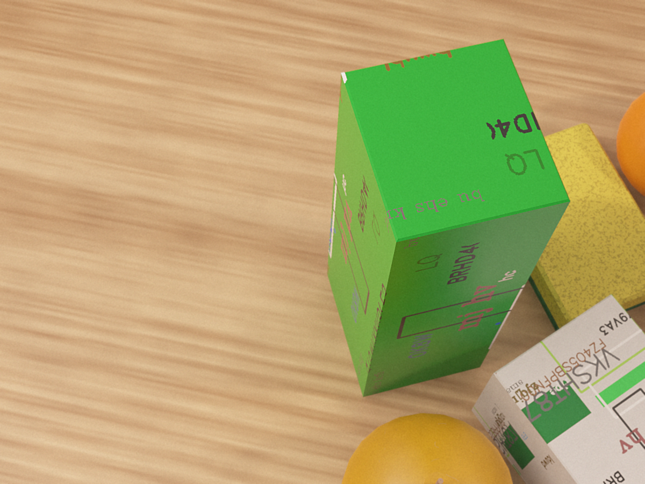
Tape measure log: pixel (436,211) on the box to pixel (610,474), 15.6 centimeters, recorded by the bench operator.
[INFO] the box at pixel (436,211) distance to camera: 32.1 centimeters
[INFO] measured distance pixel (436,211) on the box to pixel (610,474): 15.6 centimeters
